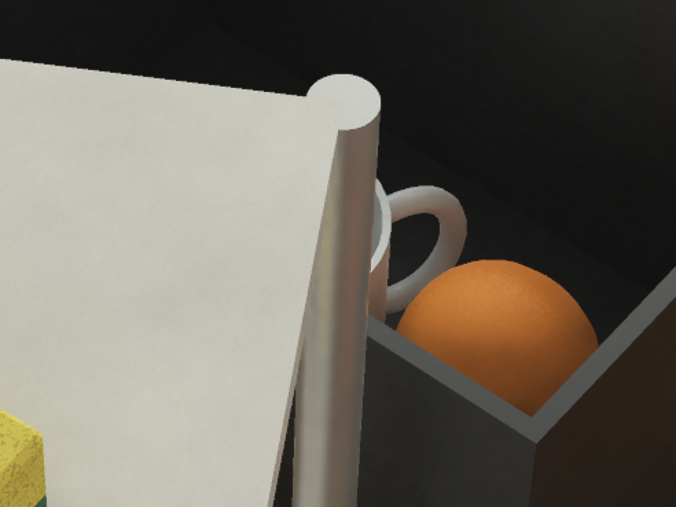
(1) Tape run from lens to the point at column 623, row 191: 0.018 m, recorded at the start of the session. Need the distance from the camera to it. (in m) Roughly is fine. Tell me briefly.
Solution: 0.018 m can't be right. It looks like about 1.28 m.
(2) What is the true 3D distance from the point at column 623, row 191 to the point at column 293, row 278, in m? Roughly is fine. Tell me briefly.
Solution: I'd say 0.39 m.
